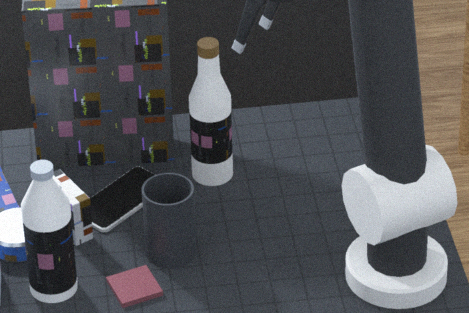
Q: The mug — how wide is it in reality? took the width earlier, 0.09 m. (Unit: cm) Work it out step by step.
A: Physical span = 9.0 cm (given)
So the width is 9.0 cm.
